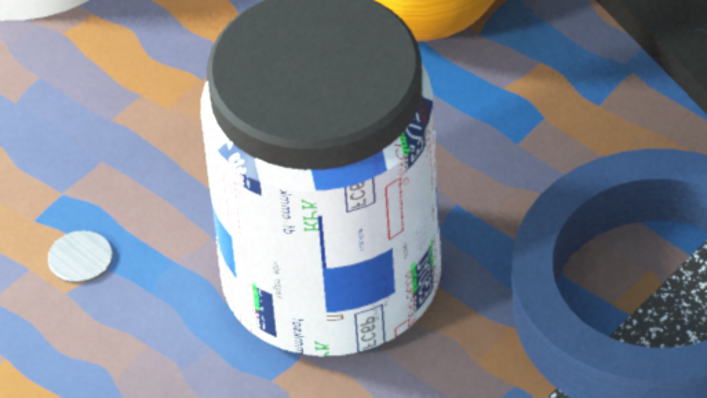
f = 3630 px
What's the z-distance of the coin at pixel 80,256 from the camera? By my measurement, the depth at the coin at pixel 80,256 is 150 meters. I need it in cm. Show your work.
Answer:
150 meters can't be right, so I'll go by the picture.
Physical size ≈ 2.2 cm
Endpoints: (48, 257), (110, 257)
Apparent size = 110 - 48 = 62 px
Depth = focal length · physical size / apparent size = 3630 · 2.2 / 62 = 128.8 cm
